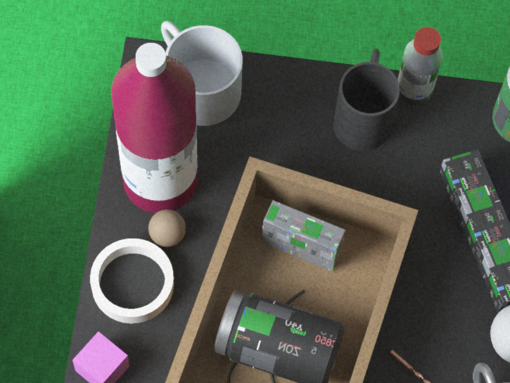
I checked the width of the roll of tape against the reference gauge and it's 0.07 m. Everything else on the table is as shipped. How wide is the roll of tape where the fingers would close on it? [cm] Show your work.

Real size ≈ 7.0 cm, as given
Answer: 7.0 cm
